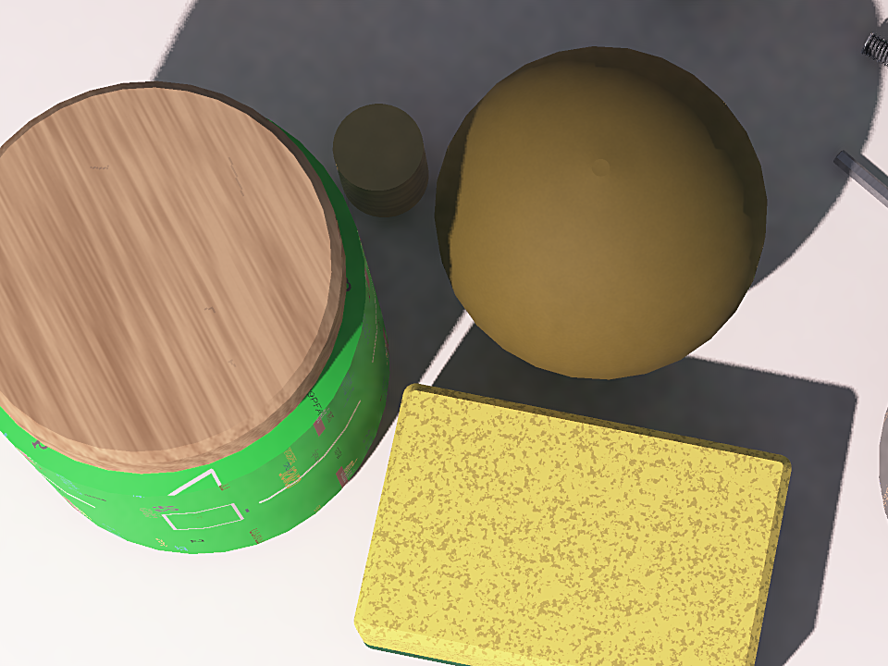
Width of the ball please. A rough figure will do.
It measures about 7 cm.
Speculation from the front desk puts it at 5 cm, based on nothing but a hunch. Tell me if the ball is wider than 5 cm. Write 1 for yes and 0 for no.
1
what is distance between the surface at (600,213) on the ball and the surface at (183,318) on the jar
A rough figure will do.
That's roughly 9 cm.
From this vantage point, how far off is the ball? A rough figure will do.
Roughly 66 cm from the viewpoint.
